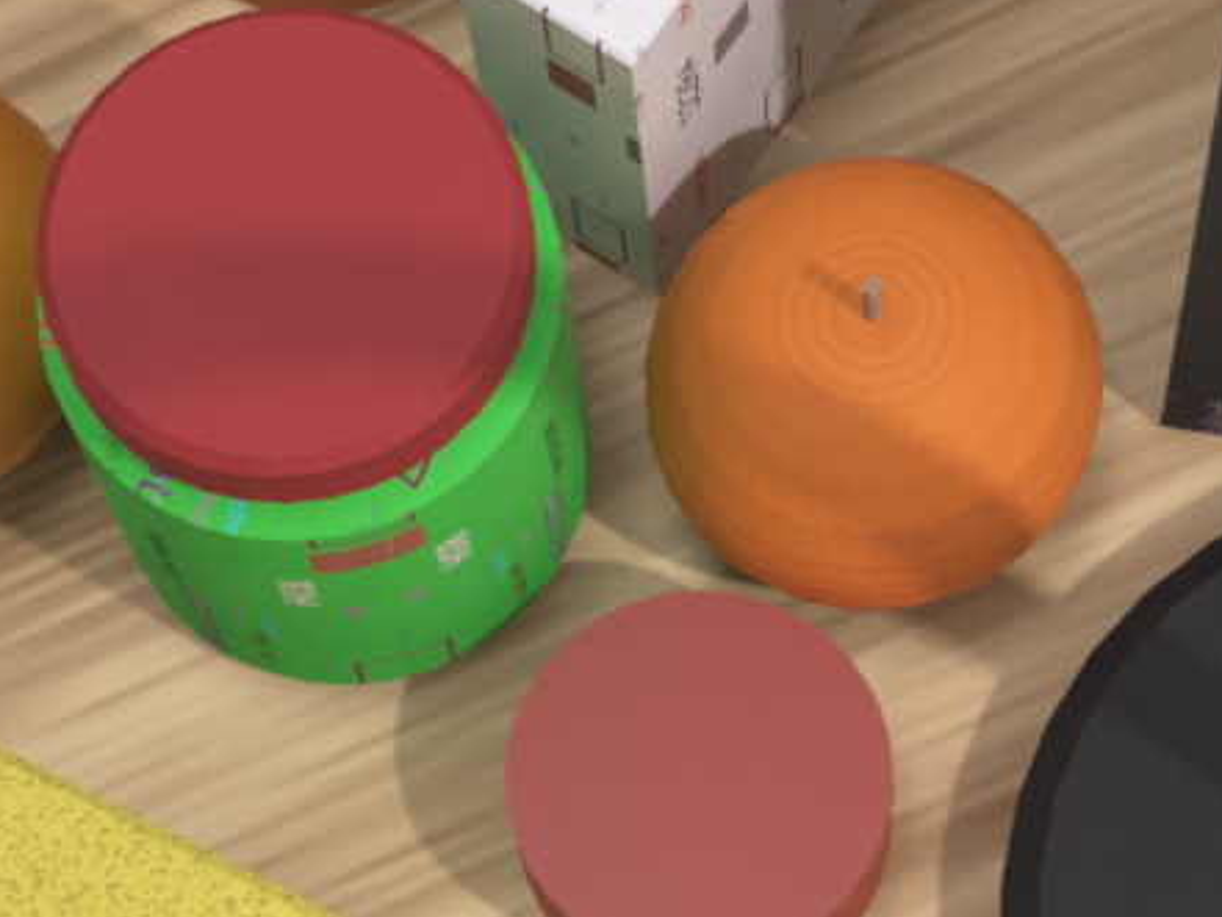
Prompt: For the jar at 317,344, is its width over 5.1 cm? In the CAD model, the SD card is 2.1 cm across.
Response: yes

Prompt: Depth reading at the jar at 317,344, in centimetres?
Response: 59.3 cm

